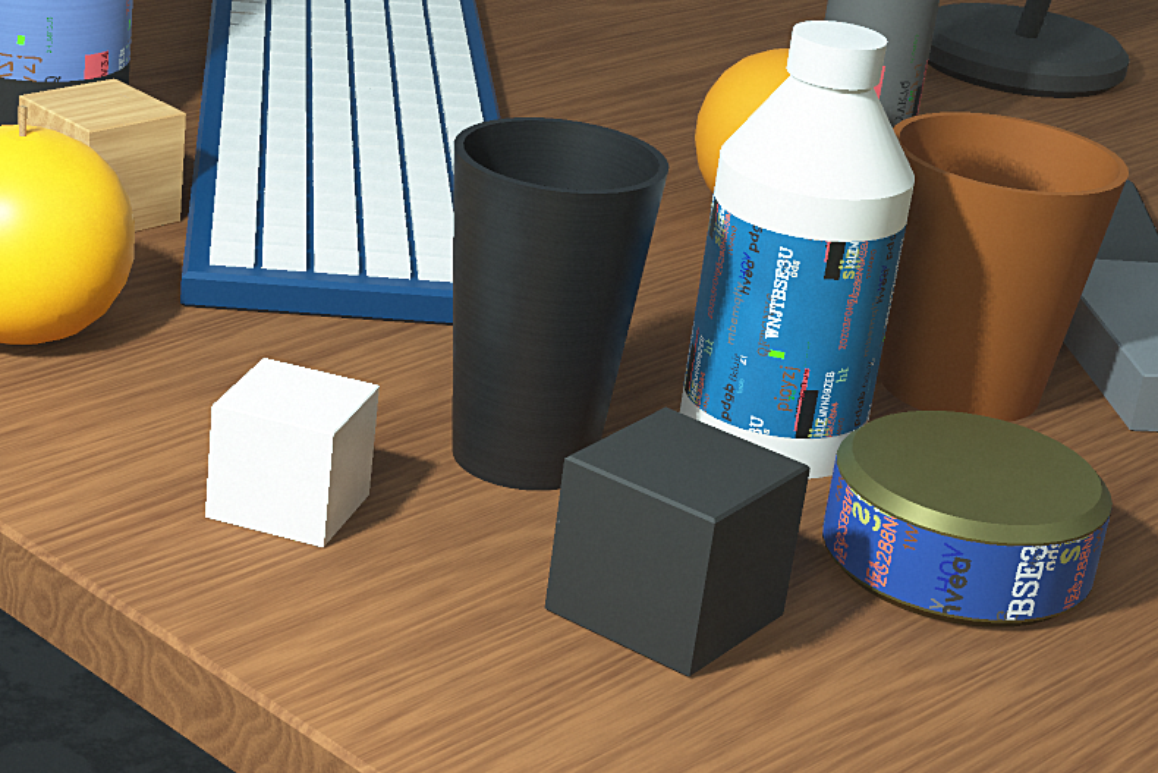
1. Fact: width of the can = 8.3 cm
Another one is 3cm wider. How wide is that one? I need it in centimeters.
11.3cm
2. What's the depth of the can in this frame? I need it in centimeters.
72.8cm
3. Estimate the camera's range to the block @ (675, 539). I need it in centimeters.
68.6cm
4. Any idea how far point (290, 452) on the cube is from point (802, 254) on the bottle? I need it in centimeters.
17.7cm
